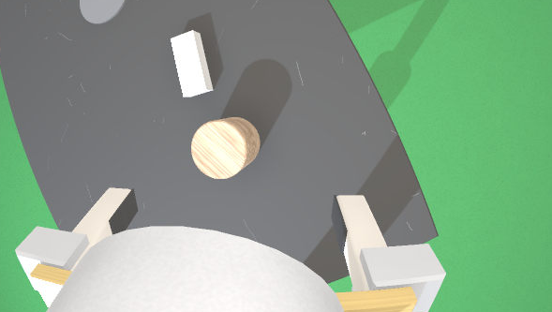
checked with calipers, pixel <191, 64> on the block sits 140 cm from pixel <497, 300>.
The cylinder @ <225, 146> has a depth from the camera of 27.4 cm.
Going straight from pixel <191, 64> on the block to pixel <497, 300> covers 140 cm.
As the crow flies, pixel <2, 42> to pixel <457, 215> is 131.9 cm.
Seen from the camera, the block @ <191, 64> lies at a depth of 30.1 cm.
